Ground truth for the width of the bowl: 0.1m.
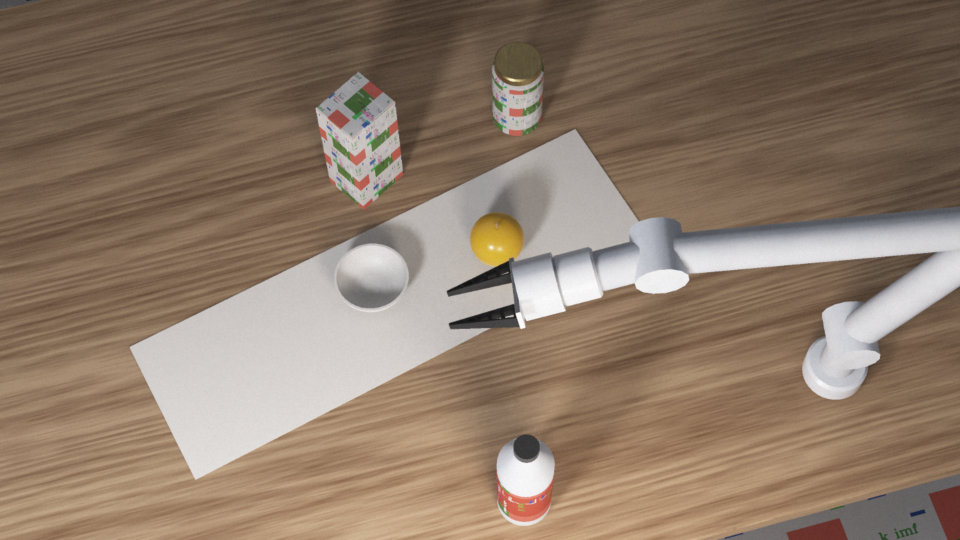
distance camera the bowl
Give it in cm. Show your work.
Actual size ~ 10.0 cm (from the question)
Opposite edges: (334, 277), (408, 277)
Size in pixels = 408 - 334 = 74 px
Focal length ~ 1550 px
Depth = focal length * actual size / size in pixels = 1550 * 10.0 / 74 = 209.5 cm
